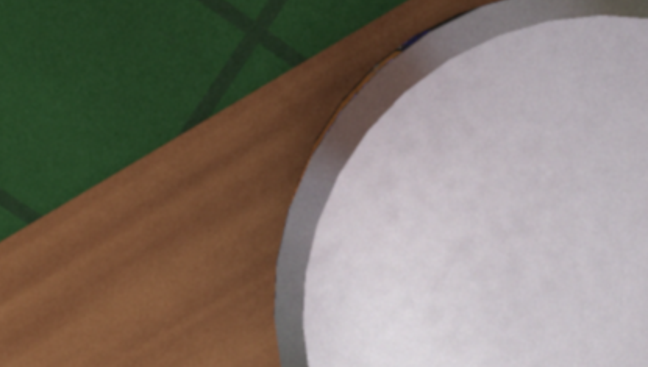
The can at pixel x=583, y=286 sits 13.4 centimetres from the camera.
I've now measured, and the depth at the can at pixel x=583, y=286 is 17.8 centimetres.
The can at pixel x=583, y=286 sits 17.8 centimetres from the camera.
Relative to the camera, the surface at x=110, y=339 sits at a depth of 22.9 centimetres.
